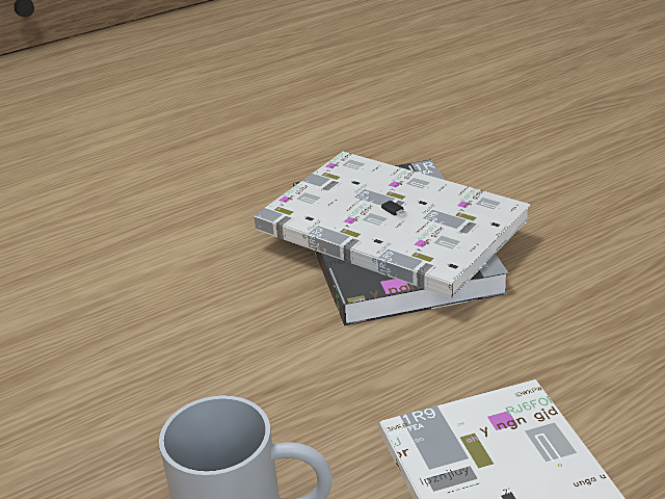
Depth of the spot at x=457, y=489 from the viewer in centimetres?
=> 66.7
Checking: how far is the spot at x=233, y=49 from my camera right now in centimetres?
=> 138
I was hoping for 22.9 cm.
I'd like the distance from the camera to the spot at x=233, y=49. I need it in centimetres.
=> 138
